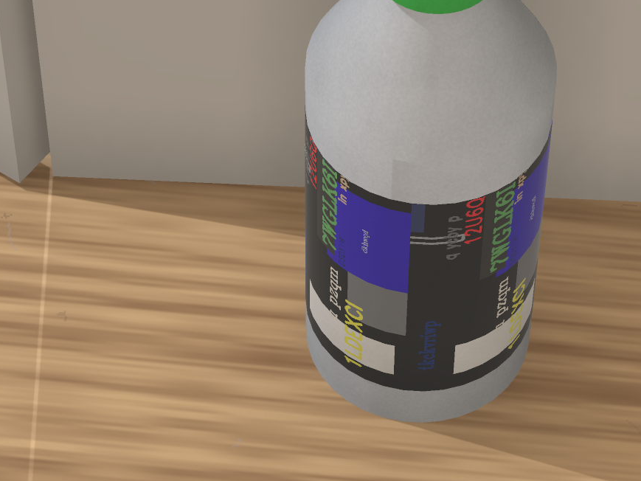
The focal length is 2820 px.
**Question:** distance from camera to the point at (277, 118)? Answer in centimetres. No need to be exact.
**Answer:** Approx. 78 centimetres.

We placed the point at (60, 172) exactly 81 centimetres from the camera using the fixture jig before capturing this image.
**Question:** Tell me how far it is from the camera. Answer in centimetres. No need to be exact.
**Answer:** 81 centimetres.

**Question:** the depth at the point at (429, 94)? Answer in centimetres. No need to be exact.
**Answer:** Approx. 66 centimetres.

